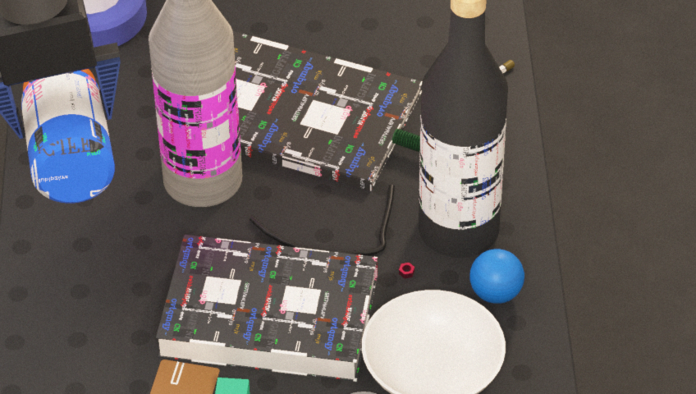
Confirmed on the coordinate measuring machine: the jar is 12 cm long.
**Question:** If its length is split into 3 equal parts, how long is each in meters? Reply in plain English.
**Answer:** That comes to 0.04 m.

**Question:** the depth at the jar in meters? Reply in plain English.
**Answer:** The depth is 1.96 m.

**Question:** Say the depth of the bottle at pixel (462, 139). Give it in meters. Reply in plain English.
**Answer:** The depth is 2.03 m.

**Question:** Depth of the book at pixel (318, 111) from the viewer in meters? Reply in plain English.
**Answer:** 2.27 m from the camera.

